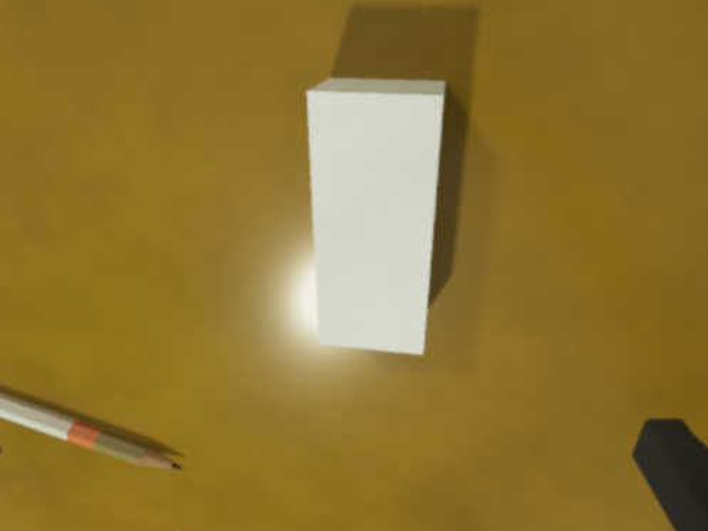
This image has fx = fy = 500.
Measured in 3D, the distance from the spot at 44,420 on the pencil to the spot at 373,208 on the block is 20 centimeters.
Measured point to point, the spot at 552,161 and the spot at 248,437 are 17 centimeters apart.
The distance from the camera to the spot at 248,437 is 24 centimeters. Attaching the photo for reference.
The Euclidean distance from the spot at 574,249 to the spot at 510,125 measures 5 centimeters.
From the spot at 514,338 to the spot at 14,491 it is 30 centimeters.
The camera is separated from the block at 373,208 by 15 centimeters.
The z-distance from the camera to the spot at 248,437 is 24 centimeters.
